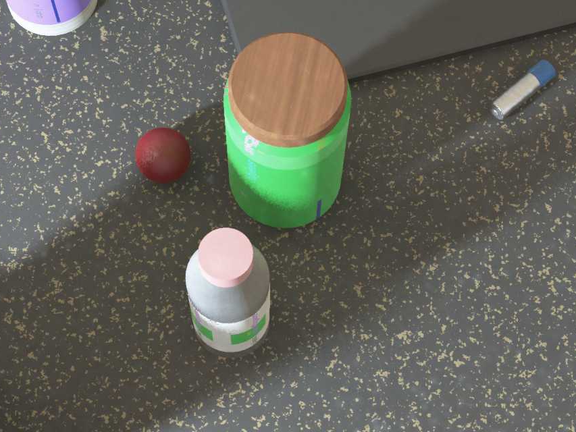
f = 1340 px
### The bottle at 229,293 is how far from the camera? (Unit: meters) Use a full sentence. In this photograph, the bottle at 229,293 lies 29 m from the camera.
Roughly 0.738 m. The 29 m figure must have the wrong number or unit.

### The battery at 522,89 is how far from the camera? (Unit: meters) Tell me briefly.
0.891 m, roughly.

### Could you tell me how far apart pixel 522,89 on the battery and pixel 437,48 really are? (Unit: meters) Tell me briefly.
About 0.063 m.

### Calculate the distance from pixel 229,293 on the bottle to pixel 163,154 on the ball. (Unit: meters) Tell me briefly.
Approximately 0.145 m.

